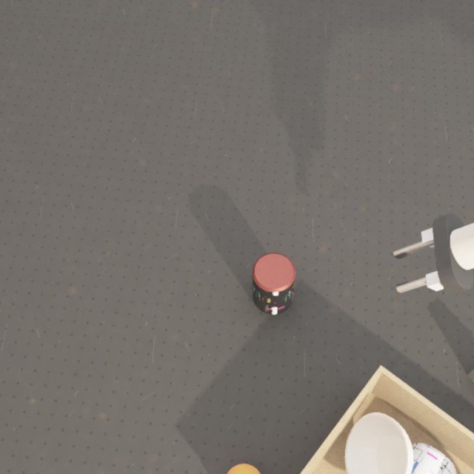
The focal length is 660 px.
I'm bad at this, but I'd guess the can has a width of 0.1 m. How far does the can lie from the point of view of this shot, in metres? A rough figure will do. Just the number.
1.12
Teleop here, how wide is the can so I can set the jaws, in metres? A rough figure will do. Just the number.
0.07
